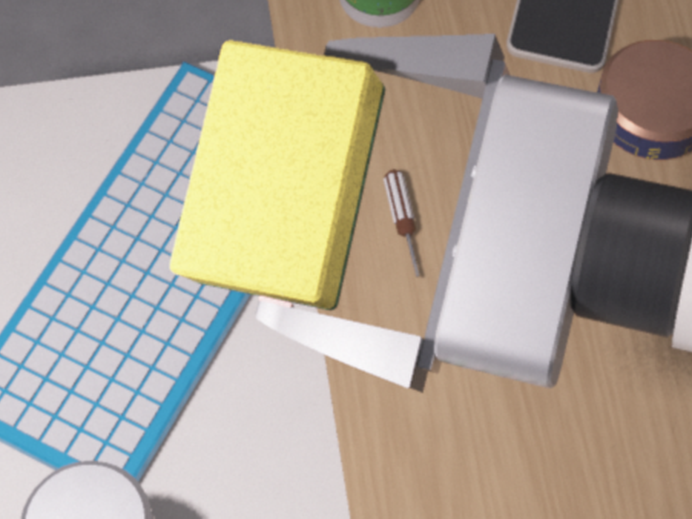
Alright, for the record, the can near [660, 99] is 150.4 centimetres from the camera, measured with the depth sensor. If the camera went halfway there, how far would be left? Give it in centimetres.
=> 75.2
